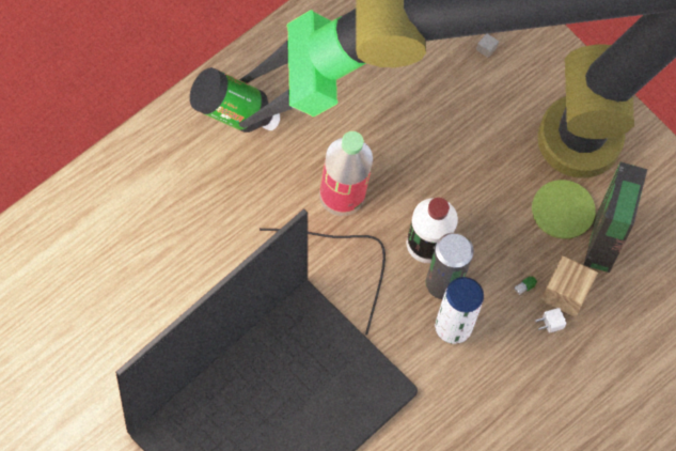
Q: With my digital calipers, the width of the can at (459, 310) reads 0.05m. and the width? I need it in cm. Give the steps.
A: True size ≈ 5.0 cm (your figure)
There's nothing to calculate: the width is 5.0 cm.
